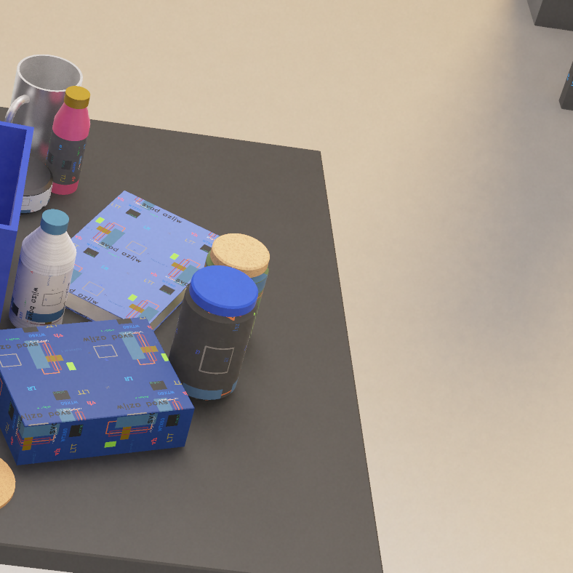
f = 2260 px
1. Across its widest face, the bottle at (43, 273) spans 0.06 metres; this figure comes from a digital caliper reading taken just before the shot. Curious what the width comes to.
0.06 metres
